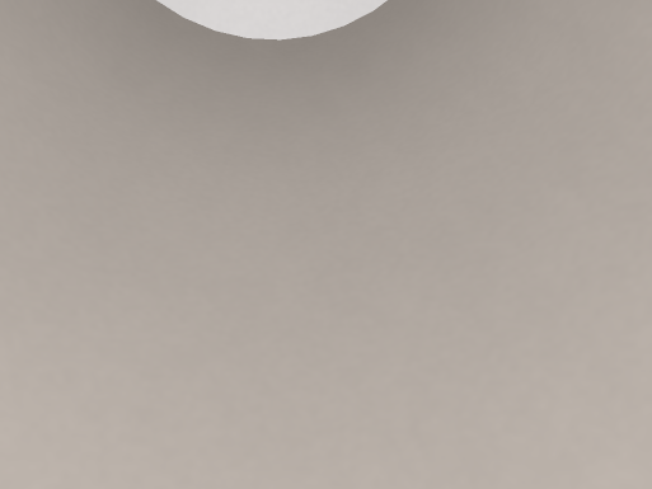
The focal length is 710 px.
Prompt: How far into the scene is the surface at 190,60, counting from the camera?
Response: roughly 8.2 cm

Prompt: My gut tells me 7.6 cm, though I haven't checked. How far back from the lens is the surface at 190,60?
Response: roughly 8.2 cm

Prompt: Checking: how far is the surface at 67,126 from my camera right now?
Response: roughly 6.1 cm

